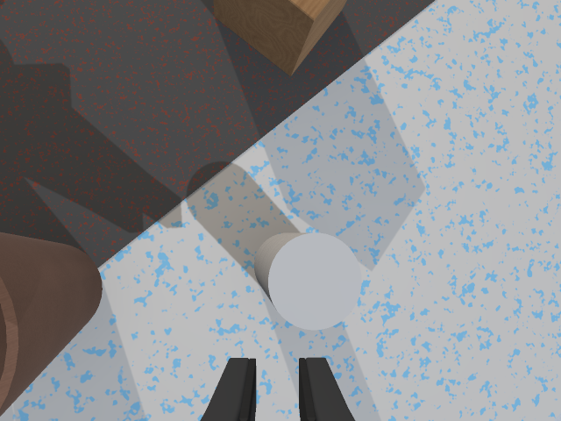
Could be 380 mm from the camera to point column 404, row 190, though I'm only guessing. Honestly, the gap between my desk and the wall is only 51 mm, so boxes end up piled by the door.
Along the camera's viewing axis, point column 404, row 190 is 233 mm out.
